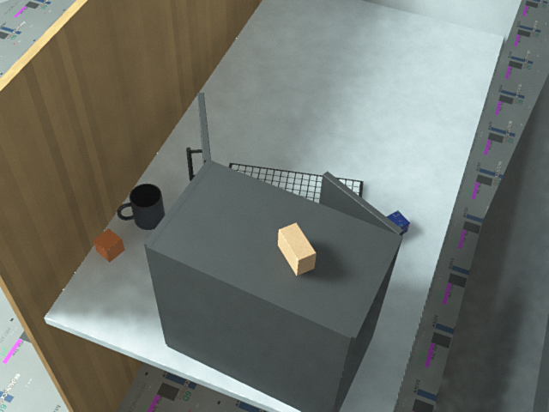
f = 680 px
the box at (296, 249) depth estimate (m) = 1.144
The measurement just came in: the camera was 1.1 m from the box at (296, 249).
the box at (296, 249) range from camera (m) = 1.1
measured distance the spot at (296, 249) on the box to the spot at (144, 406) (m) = 1.402
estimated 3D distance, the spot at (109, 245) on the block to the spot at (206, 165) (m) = 0.405
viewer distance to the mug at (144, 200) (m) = 1.648
